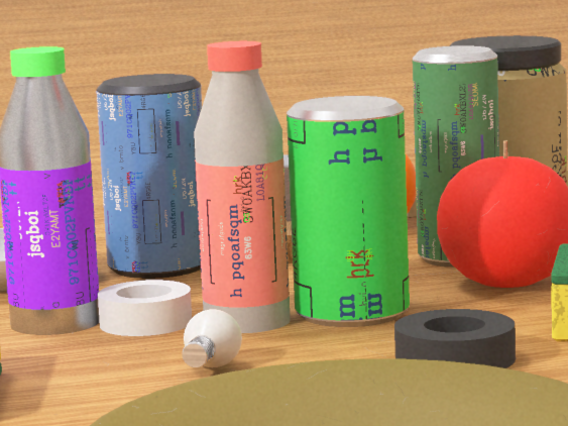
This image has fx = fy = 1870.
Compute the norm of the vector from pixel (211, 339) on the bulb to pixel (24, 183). 15.7 cm
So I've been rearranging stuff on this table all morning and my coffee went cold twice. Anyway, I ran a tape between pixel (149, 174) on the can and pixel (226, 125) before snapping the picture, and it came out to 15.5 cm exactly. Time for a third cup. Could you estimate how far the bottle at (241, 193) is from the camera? 106.3 cm
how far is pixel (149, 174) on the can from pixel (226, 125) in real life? 15.5 cm
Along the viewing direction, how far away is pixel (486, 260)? 112.5 cm
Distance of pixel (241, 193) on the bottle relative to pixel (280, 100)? 91.9 cm
